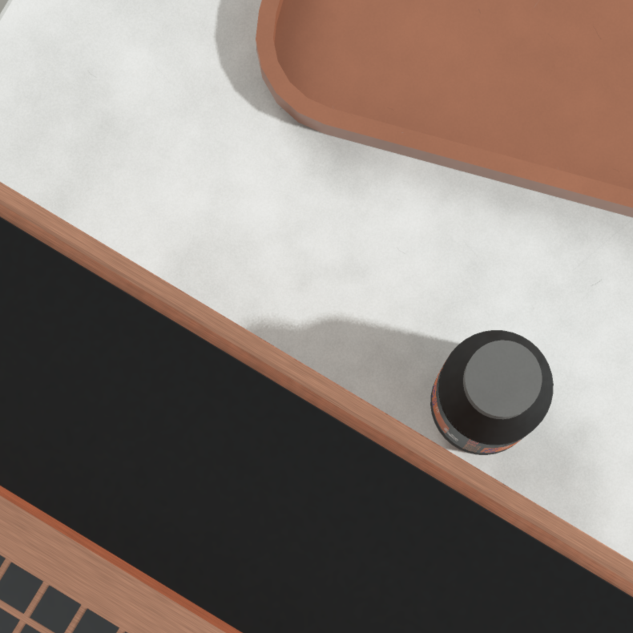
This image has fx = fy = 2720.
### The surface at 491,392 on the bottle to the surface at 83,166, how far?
Roughly 9.3 inches.

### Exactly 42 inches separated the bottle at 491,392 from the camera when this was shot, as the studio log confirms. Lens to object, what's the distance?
I'll go with the given 42 inches.

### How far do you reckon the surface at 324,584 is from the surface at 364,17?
I get 10.5 inches.

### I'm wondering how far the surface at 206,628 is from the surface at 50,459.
I get 4.2 inches.

